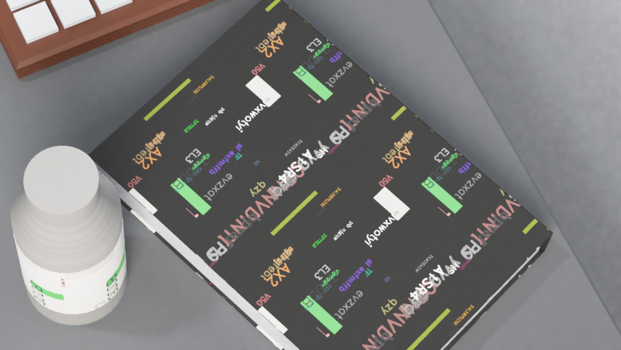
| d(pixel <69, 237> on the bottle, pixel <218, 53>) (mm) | 149 |
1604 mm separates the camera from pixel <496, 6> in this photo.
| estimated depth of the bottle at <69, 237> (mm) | 786 |
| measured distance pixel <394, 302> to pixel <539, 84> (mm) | 756 |
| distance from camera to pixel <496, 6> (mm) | 1604 |
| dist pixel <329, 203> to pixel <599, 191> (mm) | 715 |
